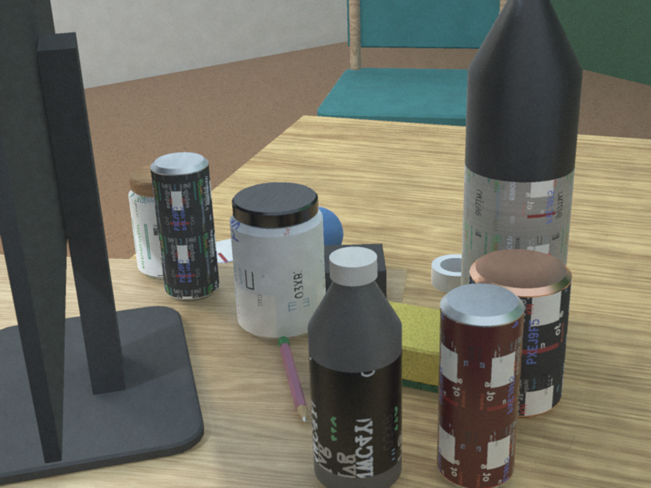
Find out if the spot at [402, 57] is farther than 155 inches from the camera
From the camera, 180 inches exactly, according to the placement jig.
Yes
